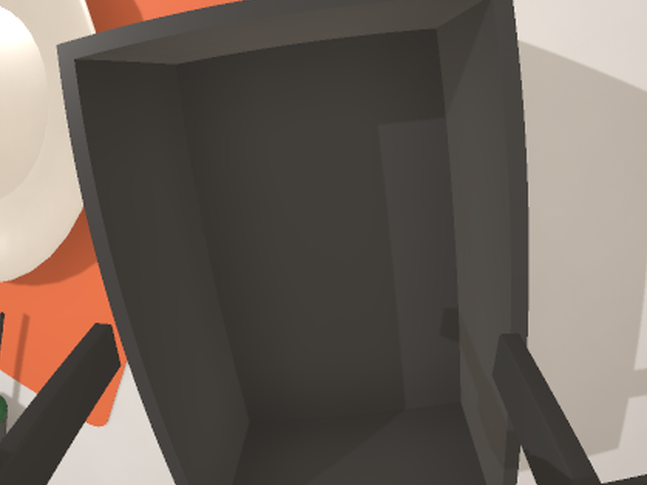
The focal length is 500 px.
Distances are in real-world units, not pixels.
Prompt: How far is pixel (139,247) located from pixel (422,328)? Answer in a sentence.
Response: It's about 0.136m.

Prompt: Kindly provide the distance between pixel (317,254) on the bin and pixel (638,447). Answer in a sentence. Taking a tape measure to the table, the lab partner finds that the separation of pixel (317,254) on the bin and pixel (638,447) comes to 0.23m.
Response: It's 0.23m, as stated.

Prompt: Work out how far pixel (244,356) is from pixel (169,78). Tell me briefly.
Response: 0.128m

